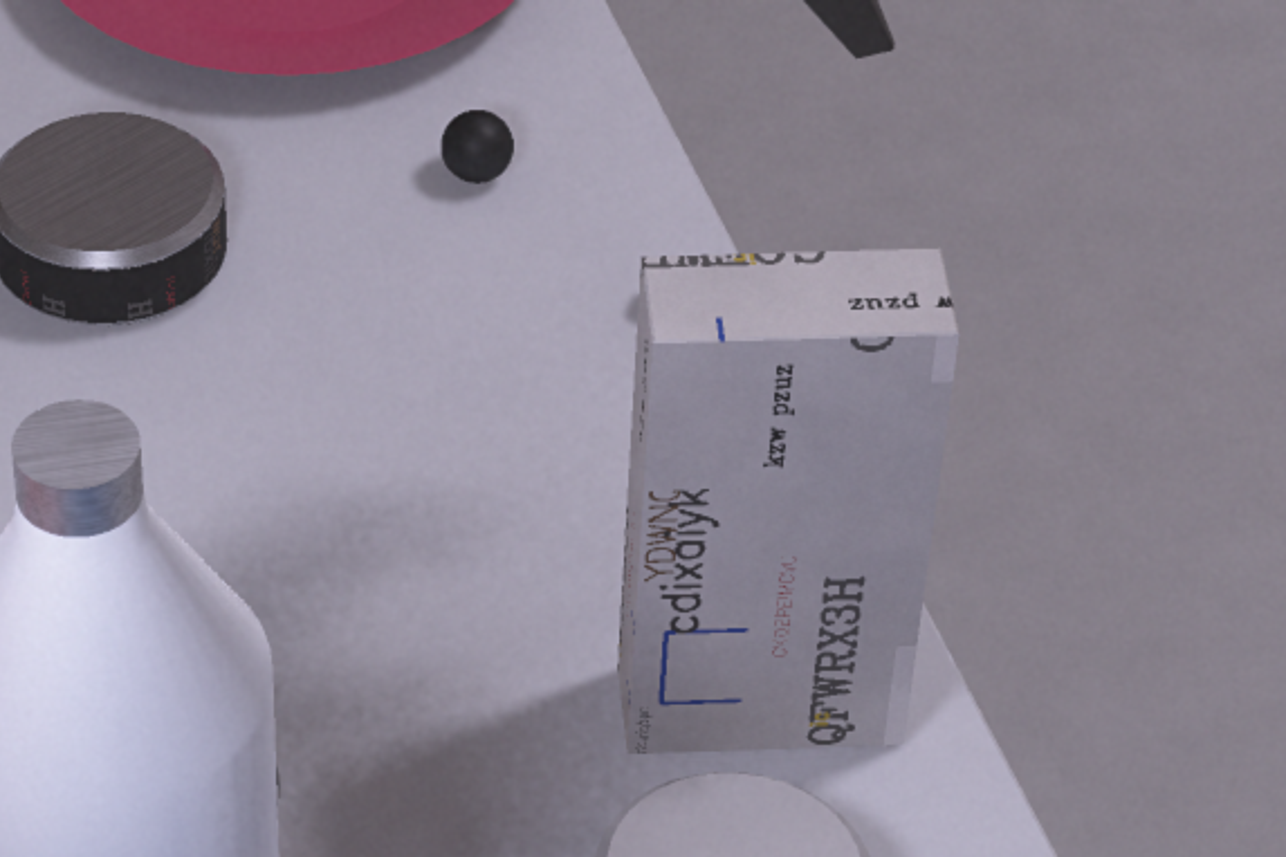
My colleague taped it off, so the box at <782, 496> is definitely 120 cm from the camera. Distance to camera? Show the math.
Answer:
Depth ~ 120.0 cm (given)
There's nothing to calculate: the depth is 120.0 cm.
